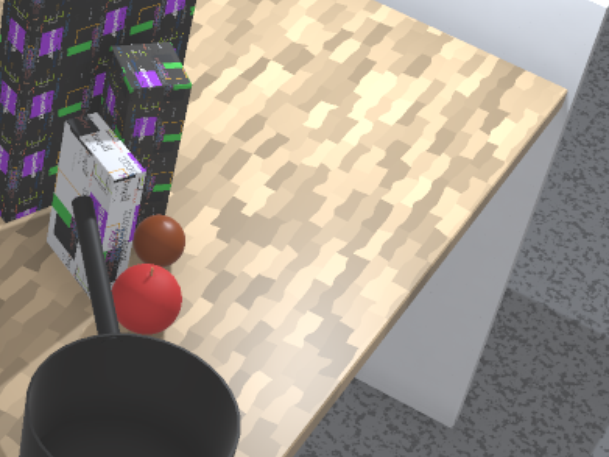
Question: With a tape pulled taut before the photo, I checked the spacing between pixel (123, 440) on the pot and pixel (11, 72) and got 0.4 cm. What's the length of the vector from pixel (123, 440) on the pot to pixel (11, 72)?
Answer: That 0.4 cm doesn't fit this picture. I'd estimate 0.4 m.

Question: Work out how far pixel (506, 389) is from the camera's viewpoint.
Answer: Around 3.02 m.

